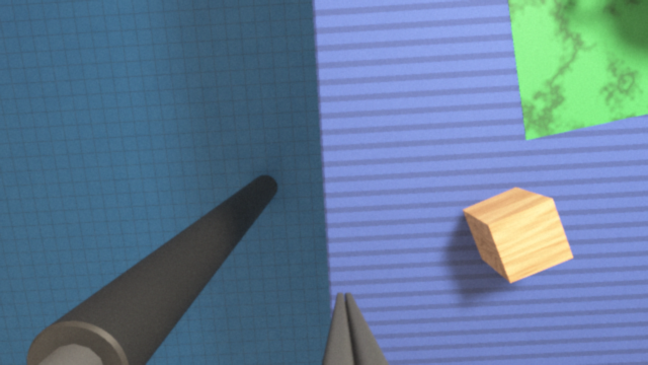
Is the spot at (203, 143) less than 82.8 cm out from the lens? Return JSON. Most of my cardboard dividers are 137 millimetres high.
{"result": false}
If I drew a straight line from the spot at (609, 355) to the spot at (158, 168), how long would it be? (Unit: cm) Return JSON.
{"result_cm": 125.8}
